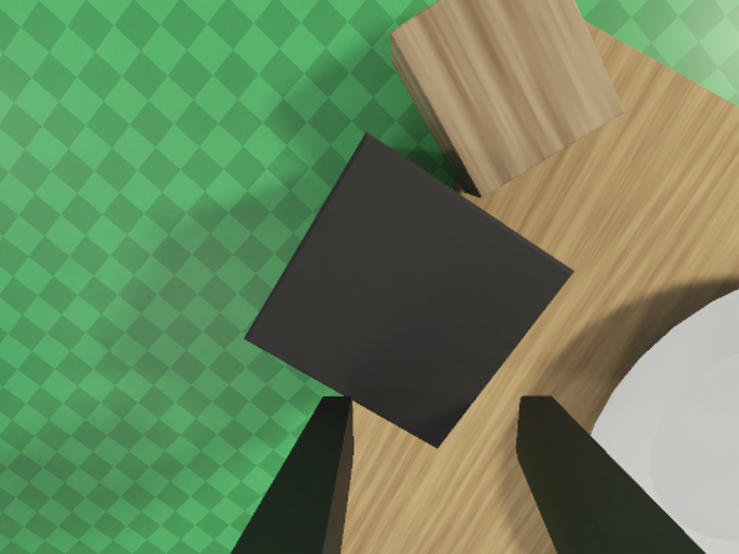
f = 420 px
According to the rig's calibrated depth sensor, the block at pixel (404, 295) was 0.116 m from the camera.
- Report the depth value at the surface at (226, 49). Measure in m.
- 0.168 m
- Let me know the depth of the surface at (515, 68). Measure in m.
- 0.125 m
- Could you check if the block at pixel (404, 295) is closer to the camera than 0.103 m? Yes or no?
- No
